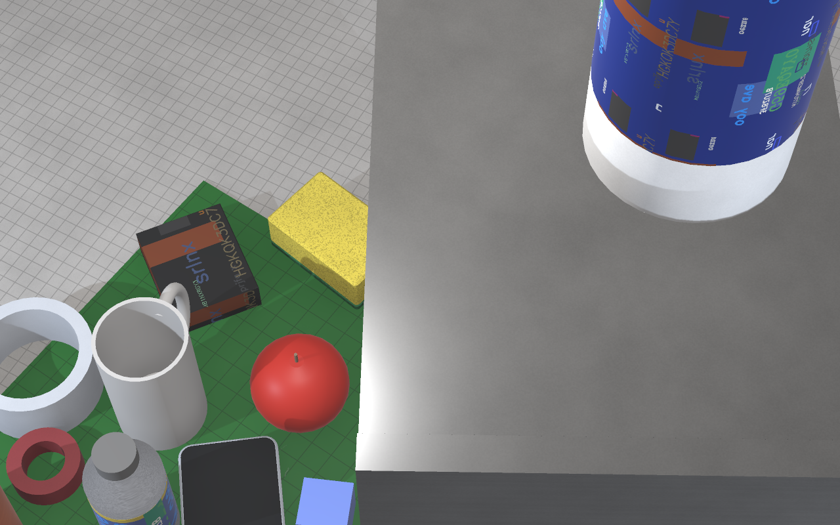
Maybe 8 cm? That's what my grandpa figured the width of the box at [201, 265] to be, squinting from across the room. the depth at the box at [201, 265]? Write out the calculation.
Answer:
Actual span ≈ 7.2 cm
Edges: (155, 286), (241, 251)
Span in the image = √((241 − 155)² + (286 − 251)²) = 93 px
Focal length ≈ 1540 px
Distance = focal length × actual span / span in the image = 1540 × 7.2 / 93 = 119.2 cm
